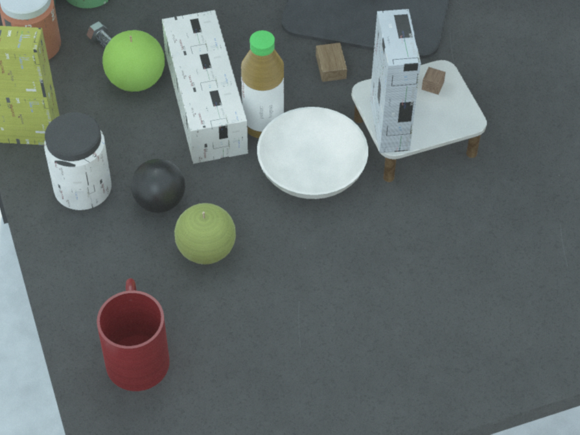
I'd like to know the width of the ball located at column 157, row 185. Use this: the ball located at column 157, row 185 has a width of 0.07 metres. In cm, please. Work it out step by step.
Actual size ≈ 7.0 cm (your figure)
Answer: 7.0 cm
